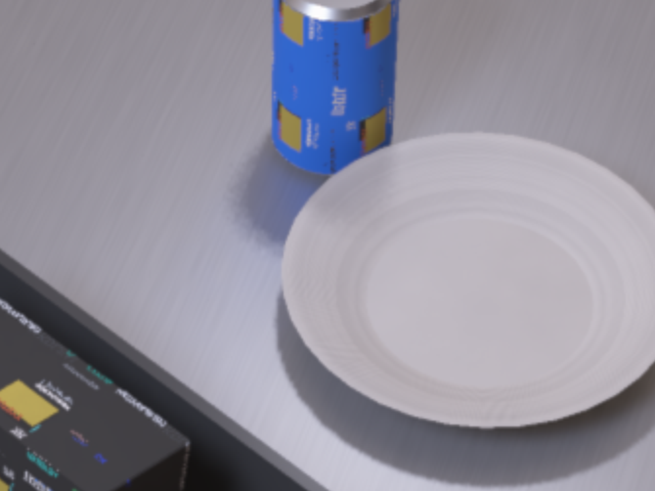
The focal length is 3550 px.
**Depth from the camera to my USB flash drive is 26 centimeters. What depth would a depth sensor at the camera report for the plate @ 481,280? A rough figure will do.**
187 centimeters.

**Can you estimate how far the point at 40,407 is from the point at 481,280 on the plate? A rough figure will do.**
30 centimeters.

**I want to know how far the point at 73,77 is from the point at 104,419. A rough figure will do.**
36 centimeters.

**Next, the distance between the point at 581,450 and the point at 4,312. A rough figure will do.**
30 centimeters.

